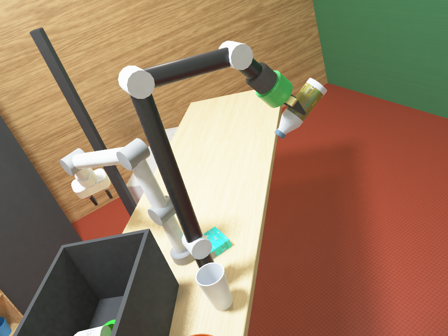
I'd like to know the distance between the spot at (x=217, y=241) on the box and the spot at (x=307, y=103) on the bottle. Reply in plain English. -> Just about 19 inches.
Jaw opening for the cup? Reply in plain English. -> My estimate is 2.6 inches.
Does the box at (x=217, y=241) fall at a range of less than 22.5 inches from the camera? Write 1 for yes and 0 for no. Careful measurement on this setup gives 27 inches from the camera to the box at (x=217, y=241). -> 0
